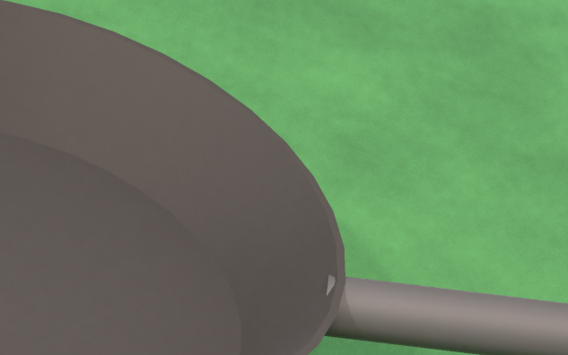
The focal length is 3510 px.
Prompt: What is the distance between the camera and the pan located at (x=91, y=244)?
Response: Roughly 1.29 metres.

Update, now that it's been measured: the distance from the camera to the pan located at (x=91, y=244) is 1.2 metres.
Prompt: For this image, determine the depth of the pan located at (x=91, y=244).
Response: 1.2 metres.

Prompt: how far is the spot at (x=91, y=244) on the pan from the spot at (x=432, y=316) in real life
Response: Roughly 0.13 metres.

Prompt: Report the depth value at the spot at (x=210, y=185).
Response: Roughly 1.22 metres.

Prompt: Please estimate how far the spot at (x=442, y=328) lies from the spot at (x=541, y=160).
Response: Roughly 0.19 metres.

